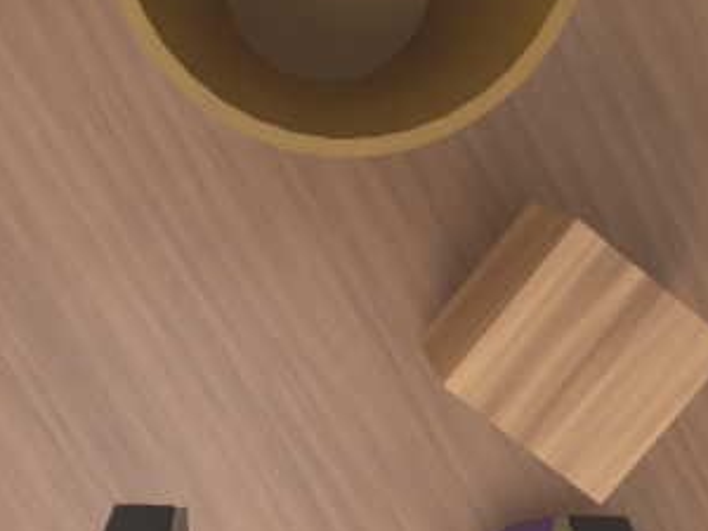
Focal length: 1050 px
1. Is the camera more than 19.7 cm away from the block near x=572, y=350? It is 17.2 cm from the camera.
No.
